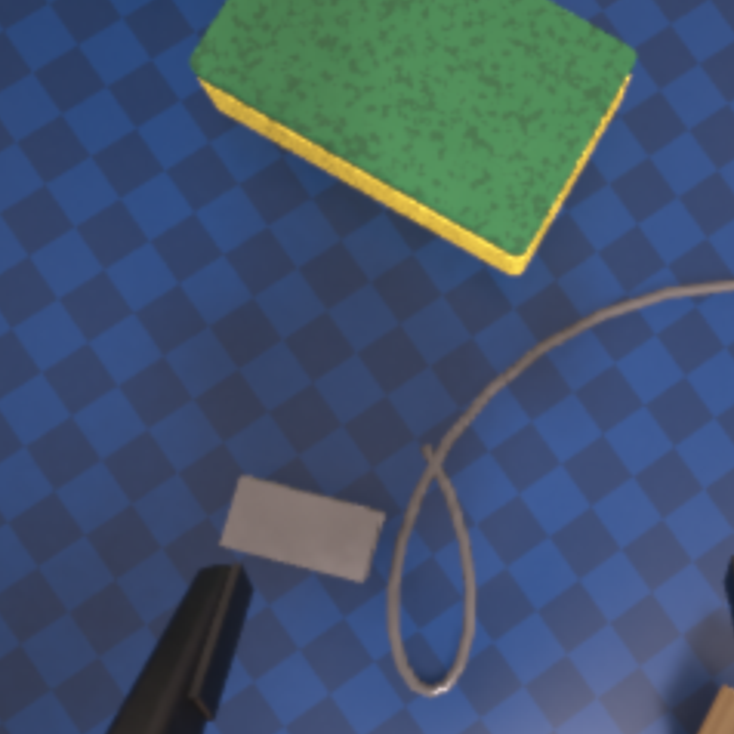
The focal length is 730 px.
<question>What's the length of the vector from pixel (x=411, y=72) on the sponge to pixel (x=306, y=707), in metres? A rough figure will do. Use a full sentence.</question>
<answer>The vector from pixel (x=411, y=72) on the sponge to pixel (x=306, y=707) has a length of 0.19 m.</answer>
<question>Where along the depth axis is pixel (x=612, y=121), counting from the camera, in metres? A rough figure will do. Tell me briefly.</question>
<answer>The range from the camera to pixel (x=612, y=121) is 0.24 m.</answer>
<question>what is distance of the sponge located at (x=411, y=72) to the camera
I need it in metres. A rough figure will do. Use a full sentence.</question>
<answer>In camera coordinates, the sponge located at (x=411, y=72) has a depth of 0.23 m.</answer>
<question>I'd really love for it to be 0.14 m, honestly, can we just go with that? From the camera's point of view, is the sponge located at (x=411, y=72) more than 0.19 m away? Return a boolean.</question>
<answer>true</answer>
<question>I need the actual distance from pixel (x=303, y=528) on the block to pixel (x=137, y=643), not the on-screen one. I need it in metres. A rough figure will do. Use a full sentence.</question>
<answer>As the crow flies, pixel (x=303, y=528) on the block to pixel (x=137, y=643) is 0.06 m.</answer>
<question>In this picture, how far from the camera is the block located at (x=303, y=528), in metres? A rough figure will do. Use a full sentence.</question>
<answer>The z-distance from the camera to the block located at (x=303, y=528) is 0.22 m.</answer>
